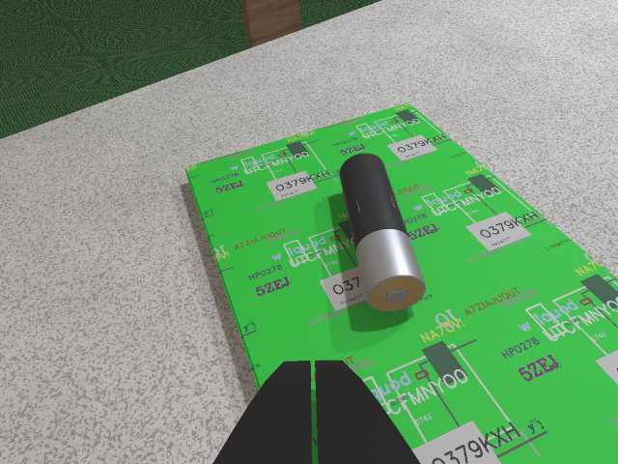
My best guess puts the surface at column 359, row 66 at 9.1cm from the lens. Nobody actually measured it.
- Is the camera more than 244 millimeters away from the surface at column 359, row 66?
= Yep.
